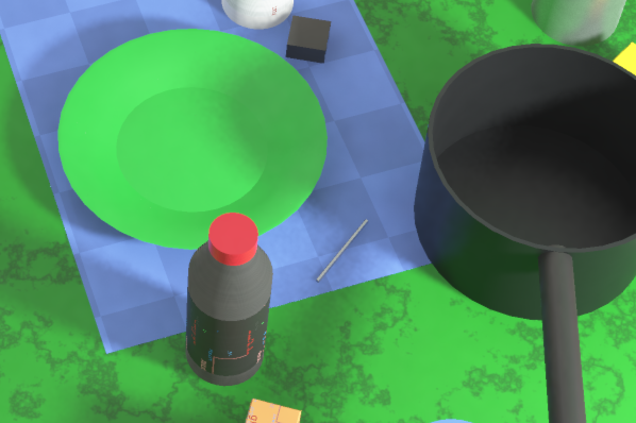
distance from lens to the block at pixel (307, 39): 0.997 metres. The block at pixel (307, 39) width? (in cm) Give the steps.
Distance from the camera = 99.7 cm (from the question)
Edges: (288, 36), (327, 42)
Apparent size = sqrt((327 - 288)^2 + (42 - 36)^2) = 39 px
Focal length ≈ 1660 px
Physical size = distance from the camera * apparent size / focal length = 99.7 * 39 / 1660 = 2.3 cm
